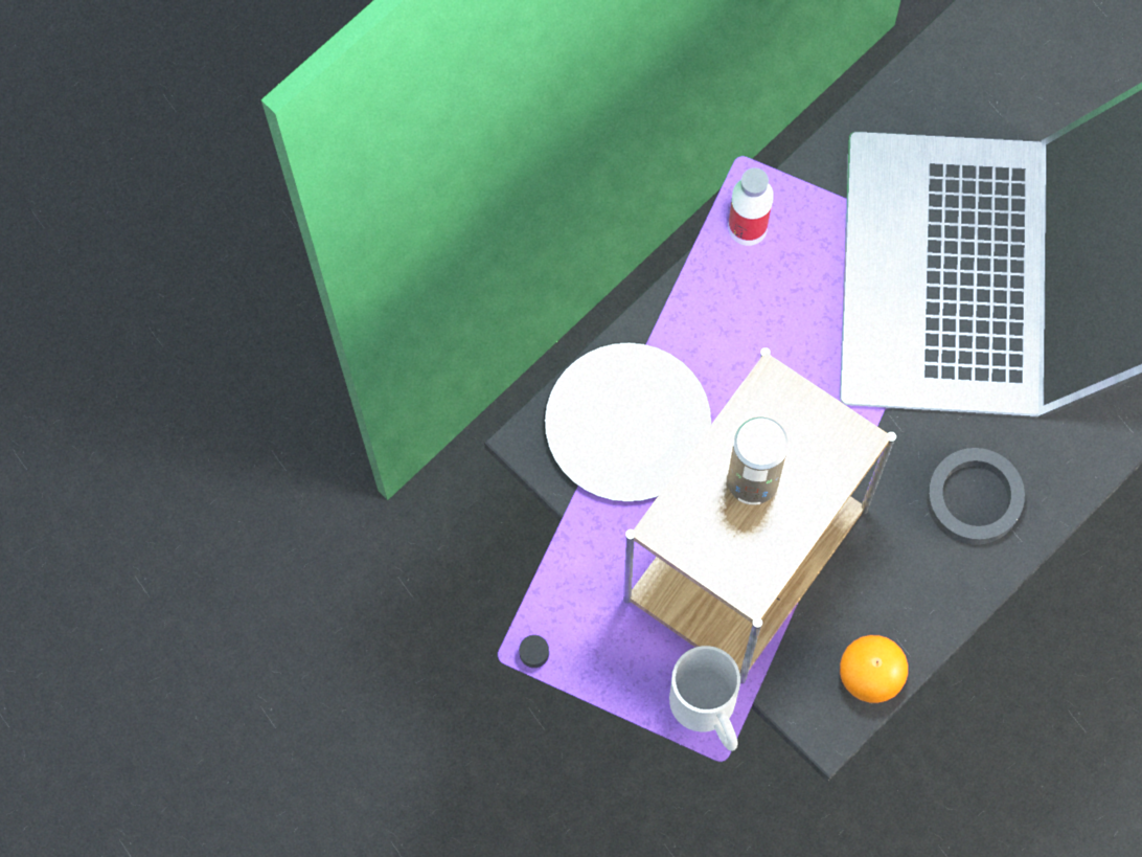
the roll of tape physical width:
0.1 m
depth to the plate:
2.86 m
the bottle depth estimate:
2.82 m
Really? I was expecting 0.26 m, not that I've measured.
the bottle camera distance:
2.82 m
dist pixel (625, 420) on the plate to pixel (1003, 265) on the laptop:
0.47 m
